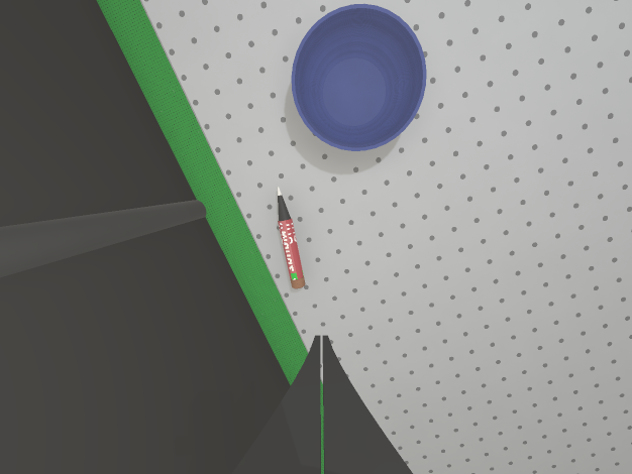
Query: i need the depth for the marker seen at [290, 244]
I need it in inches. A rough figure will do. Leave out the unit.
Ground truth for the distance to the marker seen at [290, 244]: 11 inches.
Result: 11
